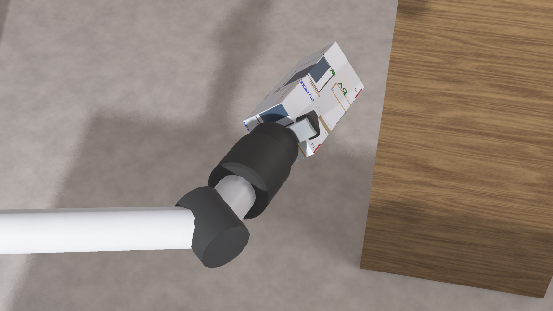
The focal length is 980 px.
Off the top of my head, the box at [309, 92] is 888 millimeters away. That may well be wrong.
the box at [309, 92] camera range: 1189 millimeters
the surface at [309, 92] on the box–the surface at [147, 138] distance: 1697 millimeters
